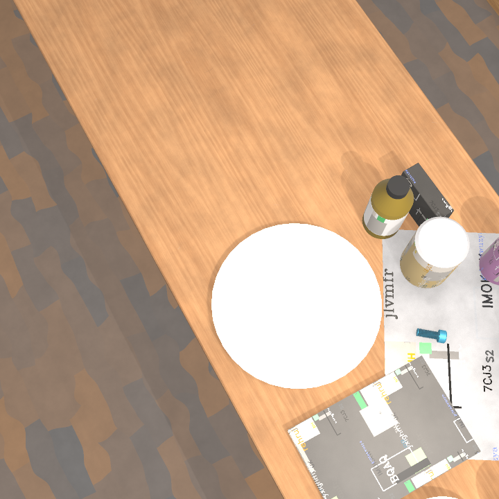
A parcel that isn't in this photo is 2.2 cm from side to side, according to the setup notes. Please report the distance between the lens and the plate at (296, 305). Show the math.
Real size: about 24.6 cm
Edges: (211, 305), (381, 305)
Size in pixels = 381 - 211 = 170 px
Focal length: about 720 px
Depth = focal length * real size / size in pixels = 720 * 24.6 / 170 = 104.2 cm
